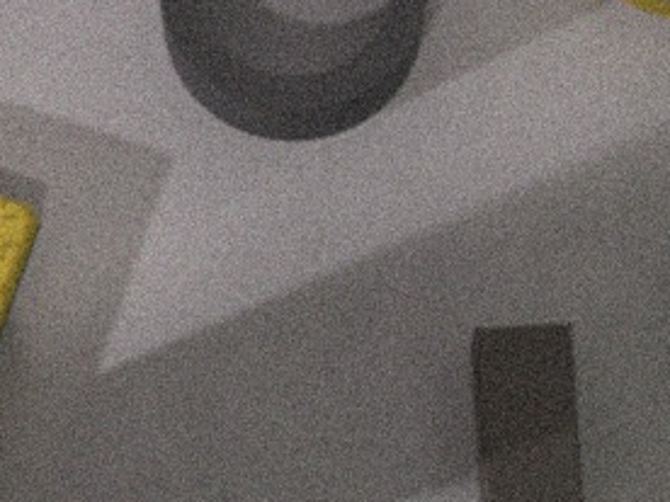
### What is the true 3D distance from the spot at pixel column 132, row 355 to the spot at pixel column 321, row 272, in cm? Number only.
8

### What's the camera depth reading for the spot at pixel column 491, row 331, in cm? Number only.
134

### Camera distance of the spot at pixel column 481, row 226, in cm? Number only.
139

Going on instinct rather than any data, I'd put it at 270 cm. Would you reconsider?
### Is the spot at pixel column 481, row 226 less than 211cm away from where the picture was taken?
Yes

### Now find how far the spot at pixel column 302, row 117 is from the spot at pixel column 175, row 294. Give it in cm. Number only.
9

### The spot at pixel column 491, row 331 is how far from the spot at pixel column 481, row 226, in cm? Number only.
6

